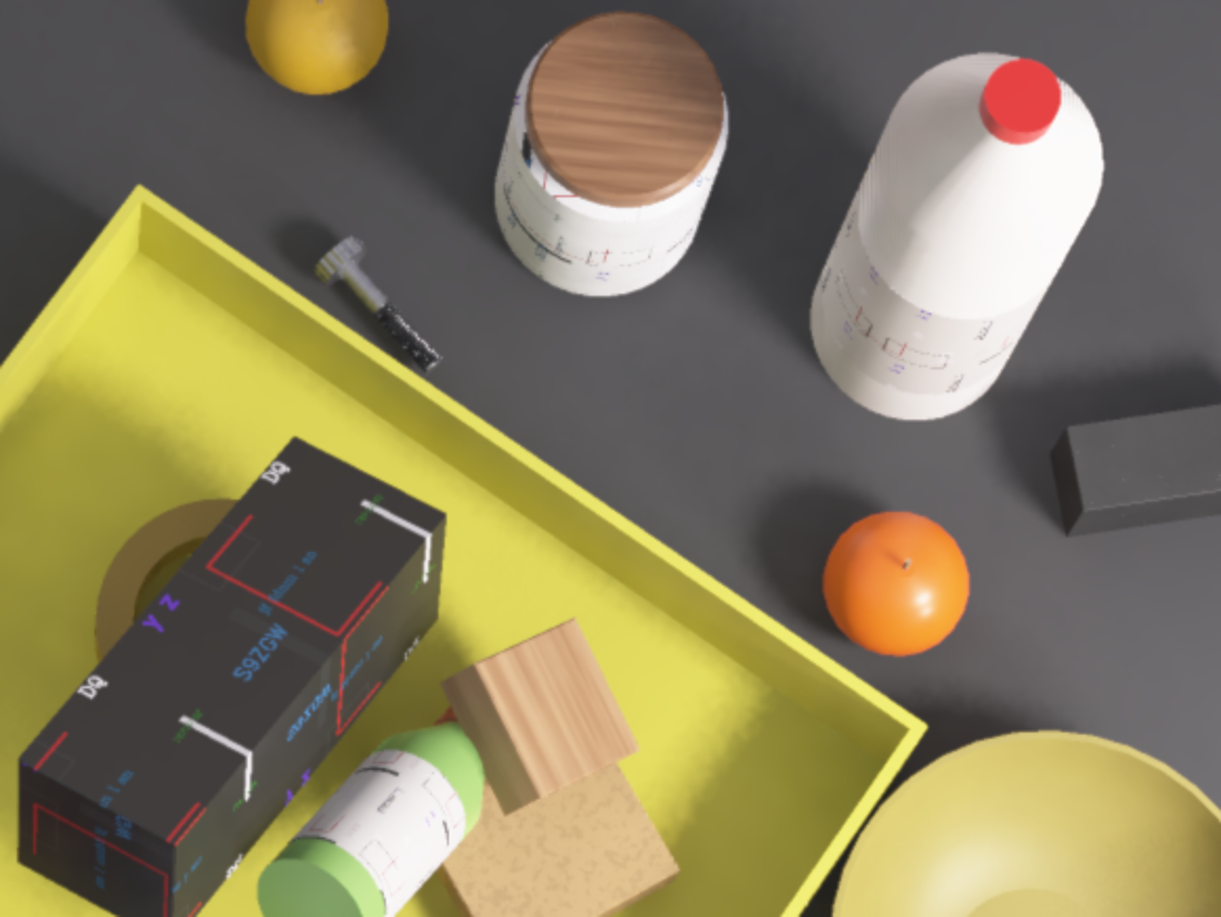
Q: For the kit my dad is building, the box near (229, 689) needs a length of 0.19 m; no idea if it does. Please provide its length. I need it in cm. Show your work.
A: Distance ≈ 253.4 cm
Endpoints: (65, 889), (391, 487)
Size in the image = √((391 - 65)² + (889 - 487)²) = 518 px
Focal length ≈ 6250 px
True size = distance · size in the image / focal length = 253.4 · 518 / 6250 = 21.0 cm
